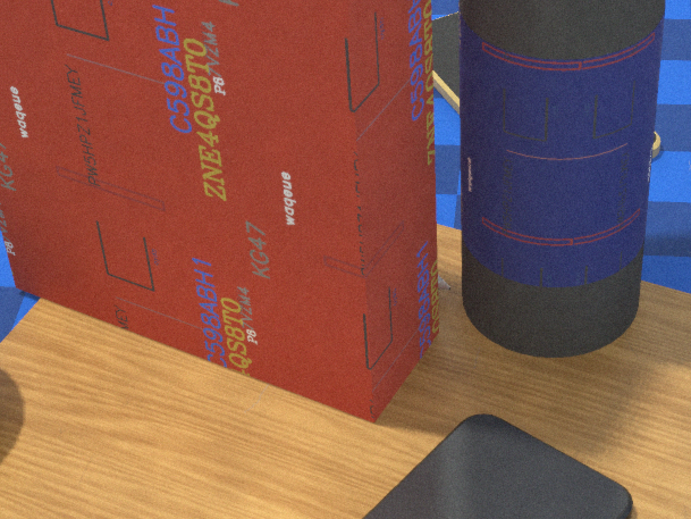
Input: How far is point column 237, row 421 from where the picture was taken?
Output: about 0.665 m
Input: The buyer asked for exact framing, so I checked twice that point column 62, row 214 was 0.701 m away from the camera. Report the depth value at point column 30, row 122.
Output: about 0.672 m
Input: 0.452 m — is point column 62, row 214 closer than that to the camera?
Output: no
